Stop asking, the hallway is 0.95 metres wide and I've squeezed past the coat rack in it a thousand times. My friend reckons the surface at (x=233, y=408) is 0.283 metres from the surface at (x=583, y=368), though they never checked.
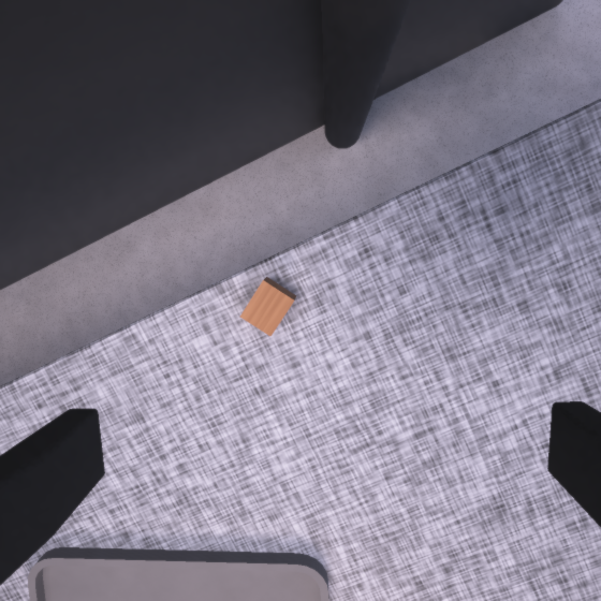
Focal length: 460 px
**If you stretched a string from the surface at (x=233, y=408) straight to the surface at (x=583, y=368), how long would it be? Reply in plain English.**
~0.294 metres

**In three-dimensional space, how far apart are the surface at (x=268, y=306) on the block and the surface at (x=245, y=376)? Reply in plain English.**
They're about 0.074 metres apart.

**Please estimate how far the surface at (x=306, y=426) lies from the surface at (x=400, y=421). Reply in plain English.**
Approximately 0.081 metres.

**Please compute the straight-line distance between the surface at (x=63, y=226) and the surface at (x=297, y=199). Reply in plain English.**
Roughly 0.541 metres.

